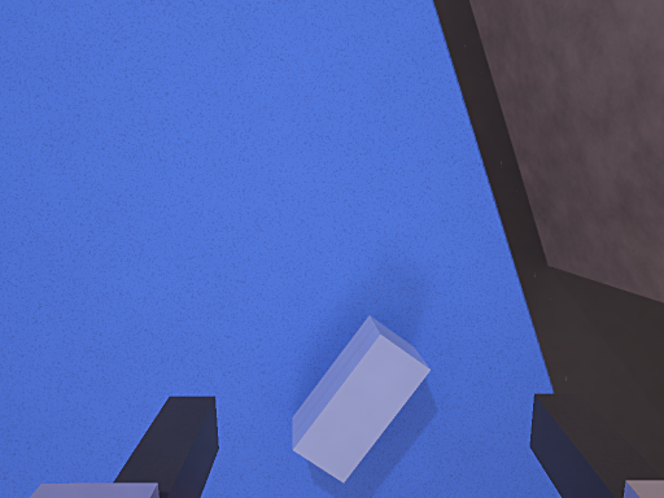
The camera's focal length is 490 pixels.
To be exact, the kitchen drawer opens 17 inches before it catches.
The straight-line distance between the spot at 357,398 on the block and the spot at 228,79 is 9.6 inches.
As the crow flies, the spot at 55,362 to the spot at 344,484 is 9.6 inches.
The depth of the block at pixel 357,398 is 13.3 inches.
